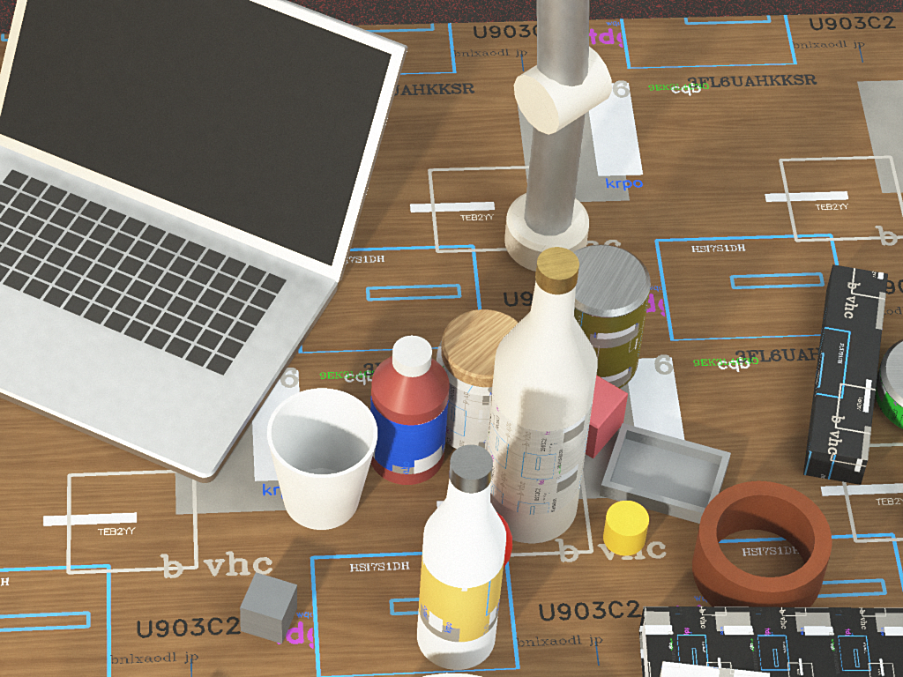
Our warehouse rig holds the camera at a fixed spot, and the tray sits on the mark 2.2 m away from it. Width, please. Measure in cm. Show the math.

Distance from the camera ≈ 220.0 cm, as given
Opposite edges: (610, 459), (720, 489)
Apparent span = √((720 - 610)² + (489 - 459)²) = 114 px
Focal length ≈ 2810 px
True span = distance from the camera × apparent span / focal length = 220.0 × 114 / 2810 = 8.9 cm
